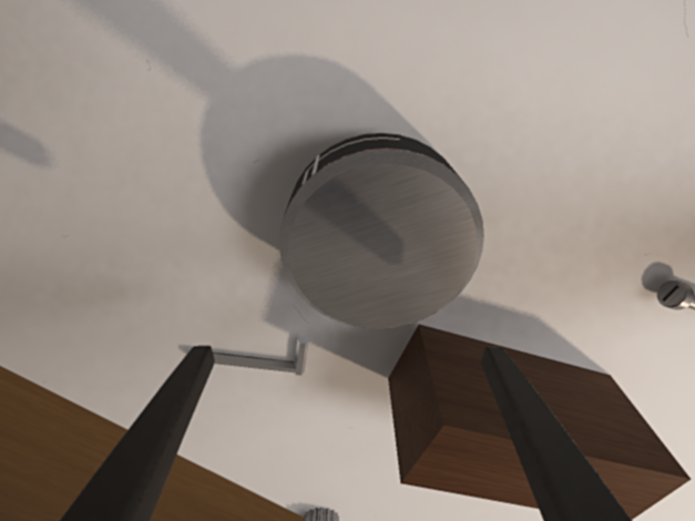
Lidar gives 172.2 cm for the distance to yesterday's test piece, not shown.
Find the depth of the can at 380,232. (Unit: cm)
14.7

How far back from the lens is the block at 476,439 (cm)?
16.5

